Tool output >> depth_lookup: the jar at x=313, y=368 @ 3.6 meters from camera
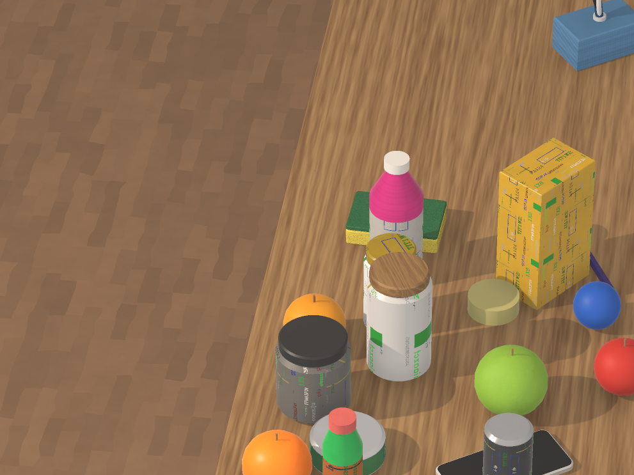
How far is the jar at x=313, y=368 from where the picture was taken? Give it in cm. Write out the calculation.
Distance = 360.0 cm (given)
So the depth is 360.0 cm.
